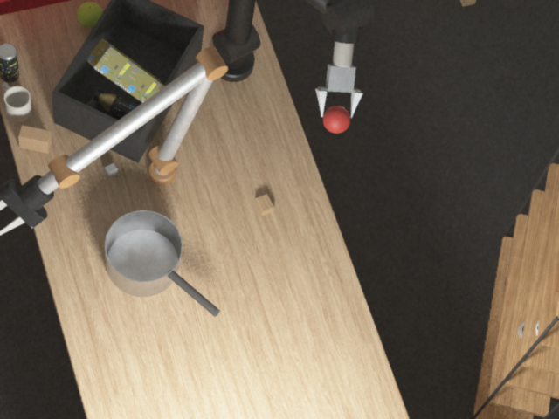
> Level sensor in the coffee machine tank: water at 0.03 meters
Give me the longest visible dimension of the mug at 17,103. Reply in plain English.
The overall length of the mug at 17,103 works out to 0.09 meters.
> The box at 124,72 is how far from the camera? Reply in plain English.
The box at 124,72 sits 3.74 meters from the camera.
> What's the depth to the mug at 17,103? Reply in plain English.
Seen from the camera, the mug at 17,103 lies at a depth of 3.93 meters.
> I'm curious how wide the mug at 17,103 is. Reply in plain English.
The width of the mug at 17,103 is 0.07 meters.
